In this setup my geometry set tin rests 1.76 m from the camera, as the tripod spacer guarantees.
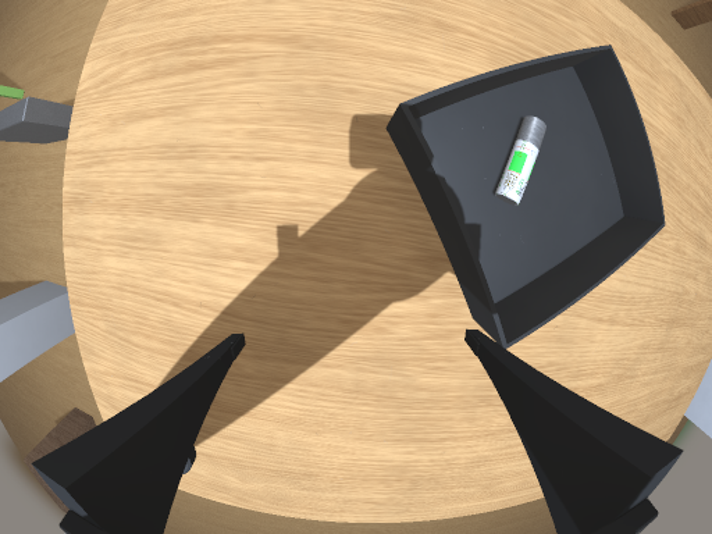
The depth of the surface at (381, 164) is 0.18 m.
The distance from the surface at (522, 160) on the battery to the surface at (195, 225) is 0.23 m.
